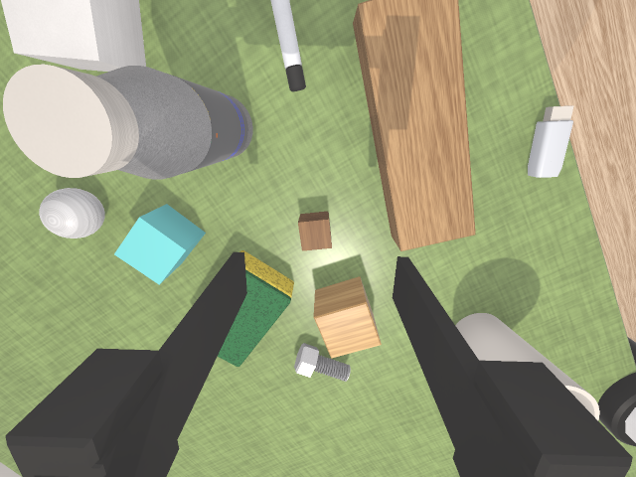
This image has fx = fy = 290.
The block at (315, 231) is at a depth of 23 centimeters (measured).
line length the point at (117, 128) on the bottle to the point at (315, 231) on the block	15.6 centimeters
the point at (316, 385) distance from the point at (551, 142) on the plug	30.7 centimeters
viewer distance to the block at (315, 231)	23 centimeters
